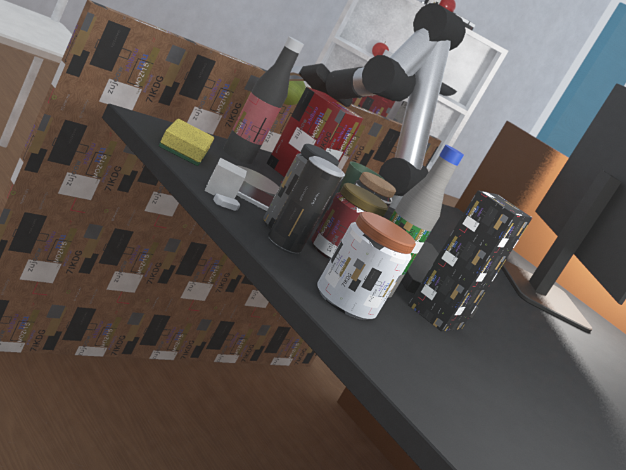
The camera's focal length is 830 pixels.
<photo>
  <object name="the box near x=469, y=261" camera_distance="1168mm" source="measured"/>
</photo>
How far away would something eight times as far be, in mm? 9344
